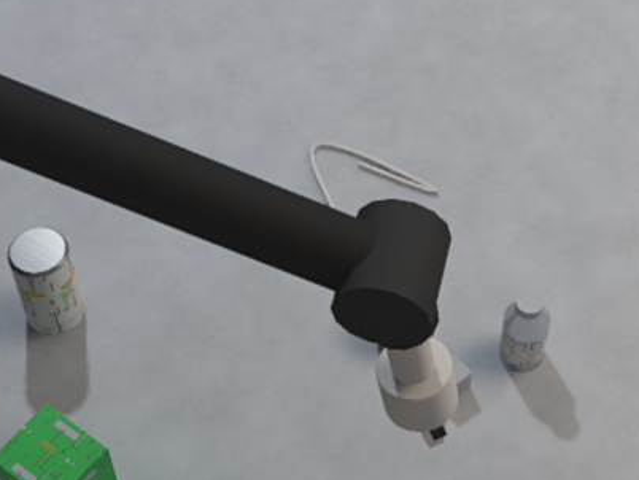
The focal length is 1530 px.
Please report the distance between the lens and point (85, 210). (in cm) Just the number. 181.8
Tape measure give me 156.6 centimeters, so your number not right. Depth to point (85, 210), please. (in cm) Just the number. 156.6
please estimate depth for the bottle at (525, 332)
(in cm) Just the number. 139
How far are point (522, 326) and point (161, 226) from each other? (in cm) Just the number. 39.4
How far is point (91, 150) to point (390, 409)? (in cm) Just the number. 33.2
